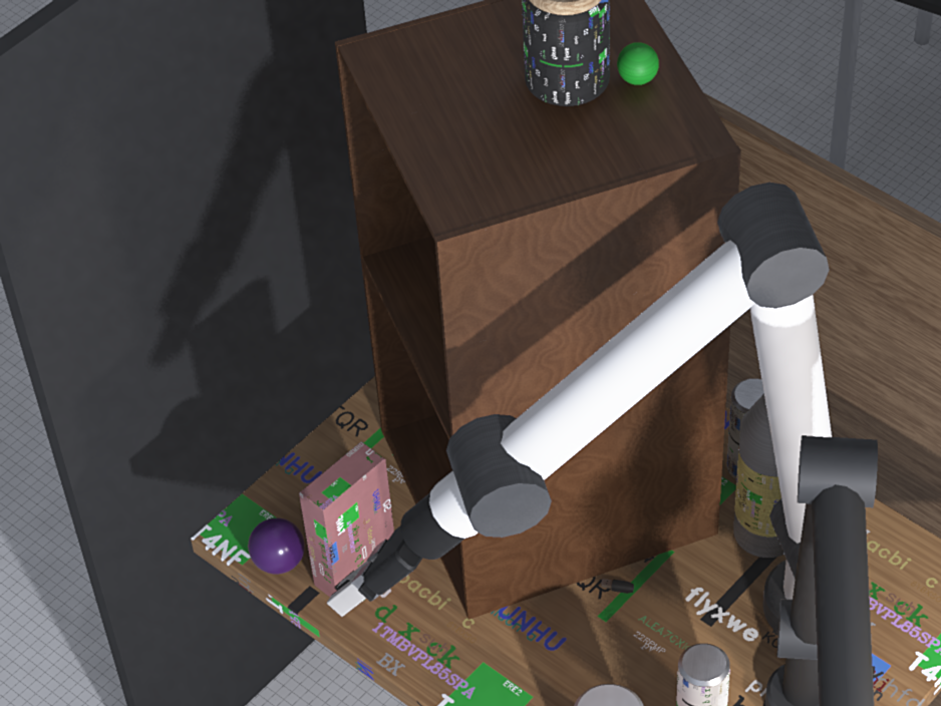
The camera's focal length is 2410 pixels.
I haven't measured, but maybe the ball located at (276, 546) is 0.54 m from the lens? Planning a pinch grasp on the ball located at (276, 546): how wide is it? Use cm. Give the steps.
Distance ≈ 266.2 cm
Endpoints: (248, 545), (304, 545)
Apparent size = 304 − 248 = 56 px
Physical size = distance × apparent size / focal length = 266.2 × 56 / 2410 = 6.2 cm
